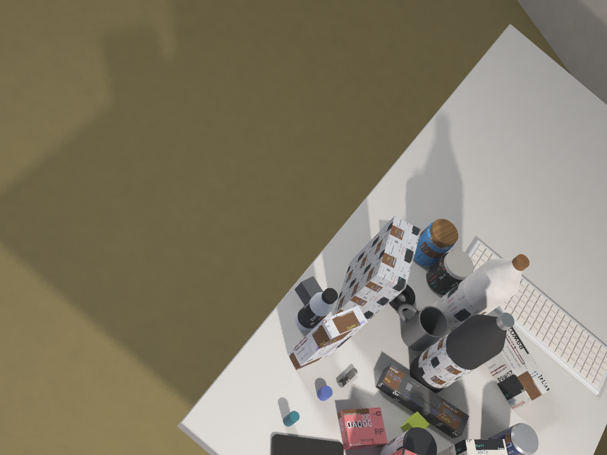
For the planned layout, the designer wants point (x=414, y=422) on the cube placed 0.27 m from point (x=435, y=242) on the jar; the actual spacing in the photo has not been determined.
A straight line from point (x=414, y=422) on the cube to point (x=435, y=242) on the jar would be 0.41 m long.
